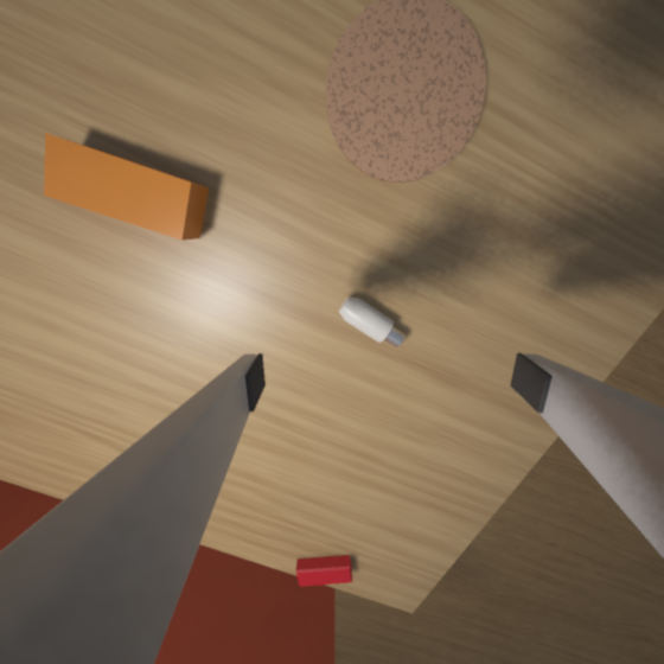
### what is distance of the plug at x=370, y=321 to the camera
20.6 cm

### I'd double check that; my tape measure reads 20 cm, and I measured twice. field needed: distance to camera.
20 cm

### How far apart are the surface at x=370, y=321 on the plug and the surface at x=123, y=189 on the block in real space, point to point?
15.9 cm

